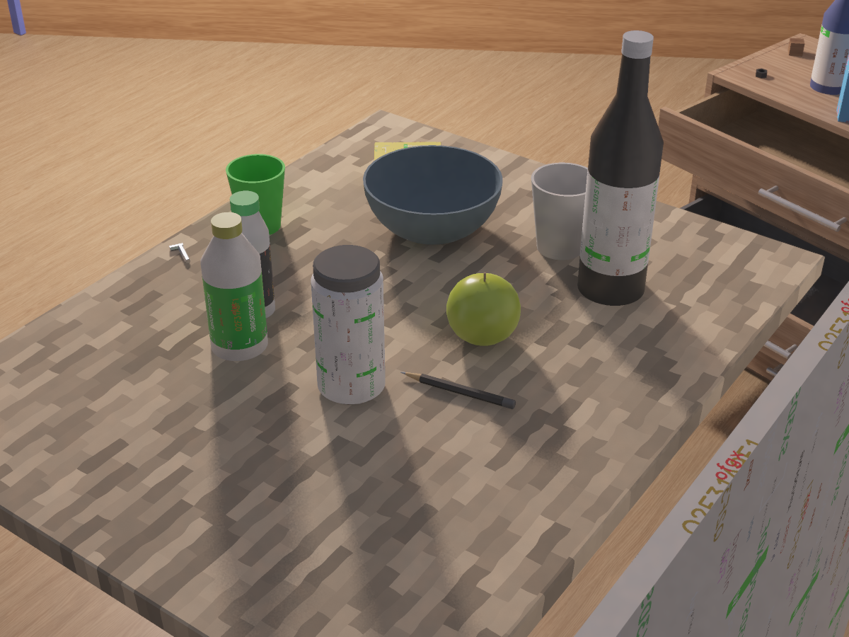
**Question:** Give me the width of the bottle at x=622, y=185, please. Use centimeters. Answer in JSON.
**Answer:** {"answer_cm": 7.5}

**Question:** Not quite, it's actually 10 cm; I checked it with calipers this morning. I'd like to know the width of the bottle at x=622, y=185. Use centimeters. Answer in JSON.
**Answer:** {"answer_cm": 10}

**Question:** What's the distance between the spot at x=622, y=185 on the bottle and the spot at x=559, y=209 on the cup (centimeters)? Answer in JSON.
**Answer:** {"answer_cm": 16.9}

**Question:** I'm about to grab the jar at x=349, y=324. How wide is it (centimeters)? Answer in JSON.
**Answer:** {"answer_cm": 9}

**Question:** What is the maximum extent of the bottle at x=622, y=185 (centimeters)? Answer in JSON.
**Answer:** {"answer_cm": 40.8}

